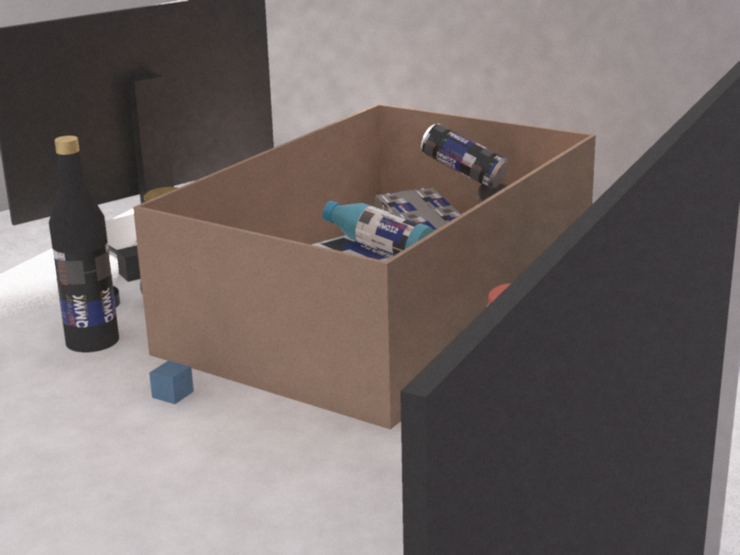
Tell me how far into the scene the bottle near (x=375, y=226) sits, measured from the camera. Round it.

166 cm

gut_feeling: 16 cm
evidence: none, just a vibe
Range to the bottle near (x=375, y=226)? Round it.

166 cm

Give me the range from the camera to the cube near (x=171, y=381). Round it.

151 cm

